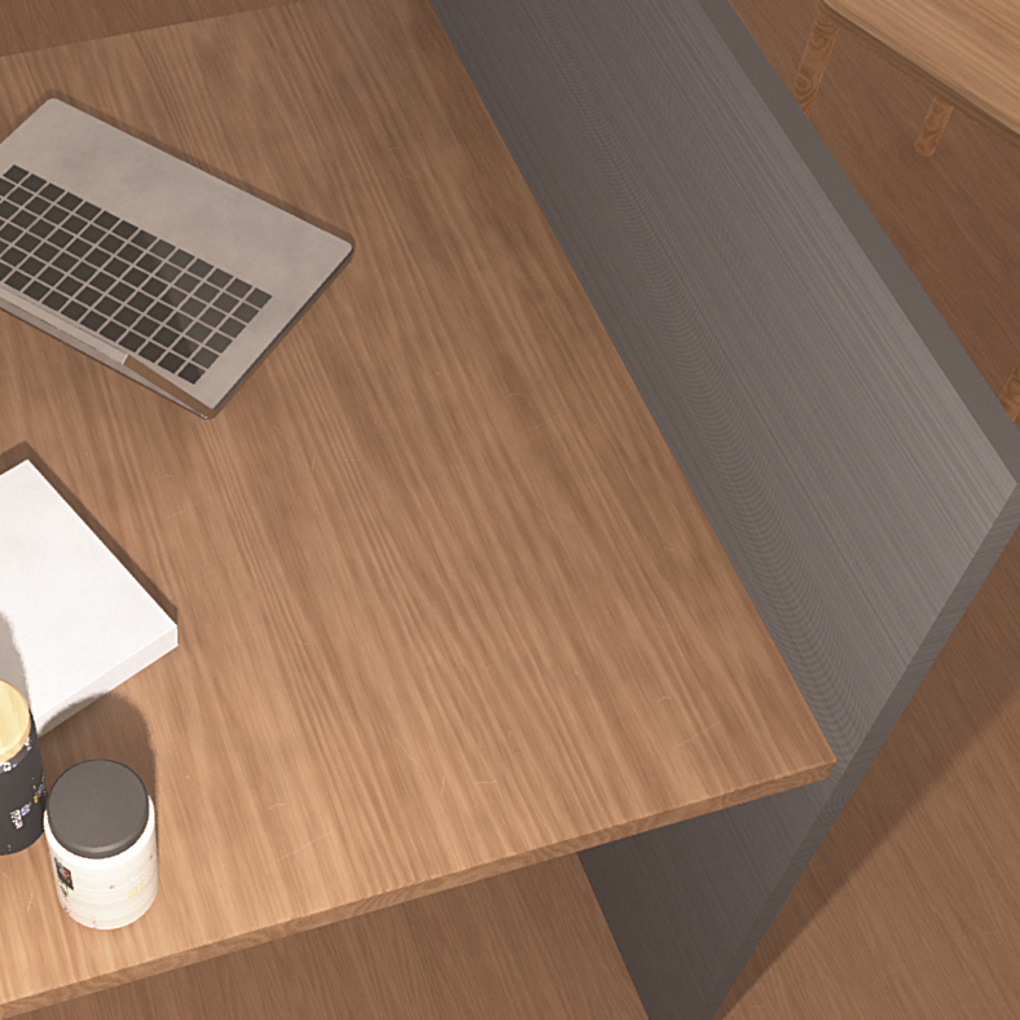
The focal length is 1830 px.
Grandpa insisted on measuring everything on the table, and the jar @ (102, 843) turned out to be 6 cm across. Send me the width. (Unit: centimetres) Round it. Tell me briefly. 6 cm wide.
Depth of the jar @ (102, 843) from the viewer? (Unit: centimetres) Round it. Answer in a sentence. The camera is 101 cm from the jar @ (102, 843).
